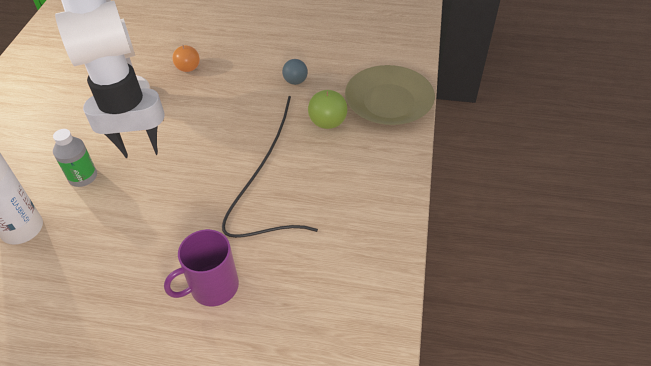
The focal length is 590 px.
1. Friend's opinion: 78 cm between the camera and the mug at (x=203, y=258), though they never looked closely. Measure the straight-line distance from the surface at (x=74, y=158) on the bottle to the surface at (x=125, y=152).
about 13.9 cm
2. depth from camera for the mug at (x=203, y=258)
about 98.5 cm
